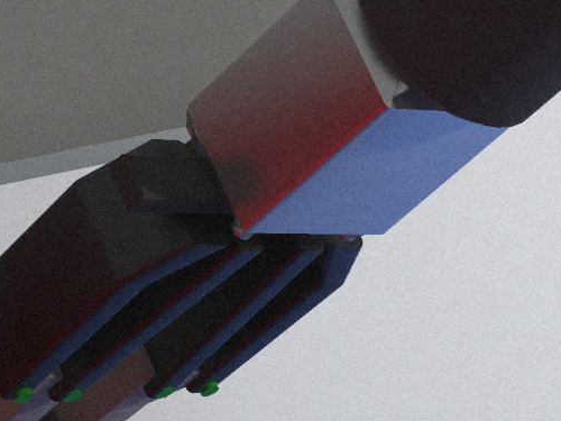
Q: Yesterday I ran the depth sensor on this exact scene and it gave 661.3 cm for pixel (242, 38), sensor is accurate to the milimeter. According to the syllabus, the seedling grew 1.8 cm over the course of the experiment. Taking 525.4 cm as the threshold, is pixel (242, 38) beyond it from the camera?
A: Yes.
